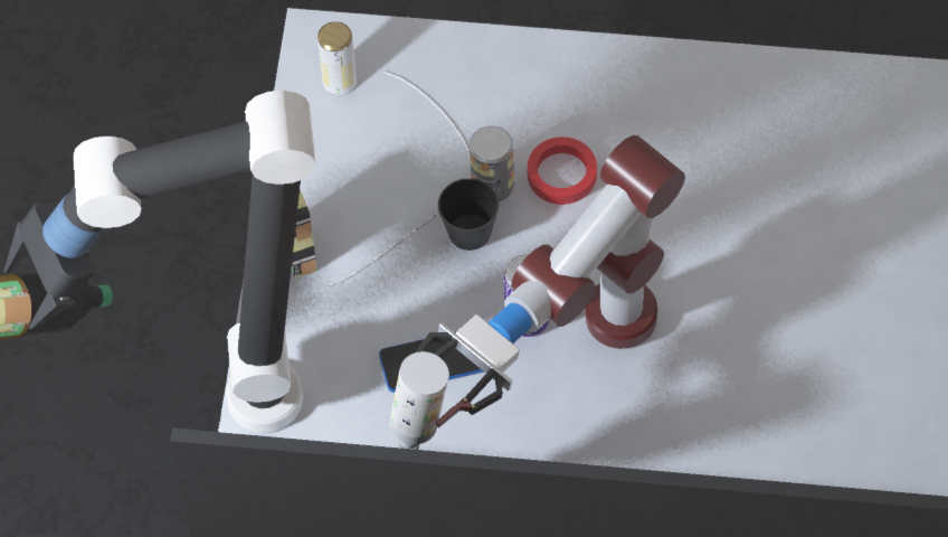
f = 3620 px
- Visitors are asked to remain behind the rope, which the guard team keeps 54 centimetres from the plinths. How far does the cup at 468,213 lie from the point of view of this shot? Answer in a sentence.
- The cup at 468,213 sits 548 centimetres from the camera.
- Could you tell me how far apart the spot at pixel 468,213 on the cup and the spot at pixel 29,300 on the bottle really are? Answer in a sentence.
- From the spot at pixel 468,213 on the cup to the spot at pixel 29,300 on the bottle it is 80 centimetres.
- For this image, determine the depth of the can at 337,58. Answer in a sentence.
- Relative to the camera, the can at 337,58 sits at a depth of 550 centimetres.
